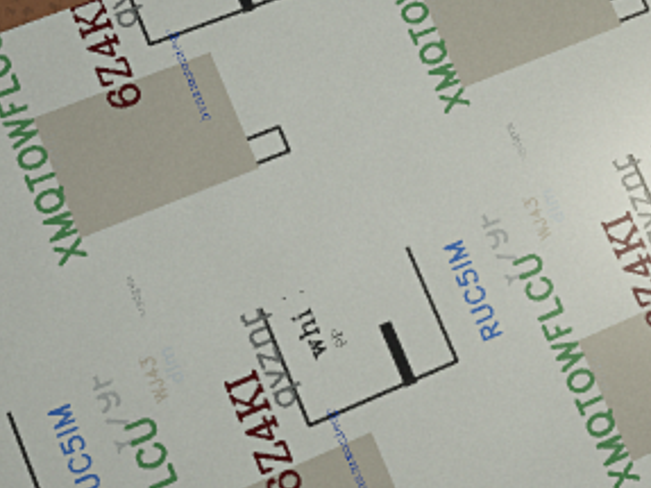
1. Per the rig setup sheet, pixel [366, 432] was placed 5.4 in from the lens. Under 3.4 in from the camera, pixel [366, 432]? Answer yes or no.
No
